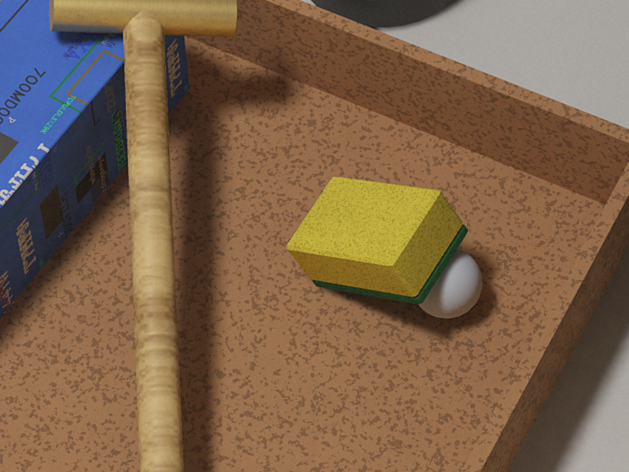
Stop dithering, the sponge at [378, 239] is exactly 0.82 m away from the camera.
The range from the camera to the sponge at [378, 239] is 0.82 m.
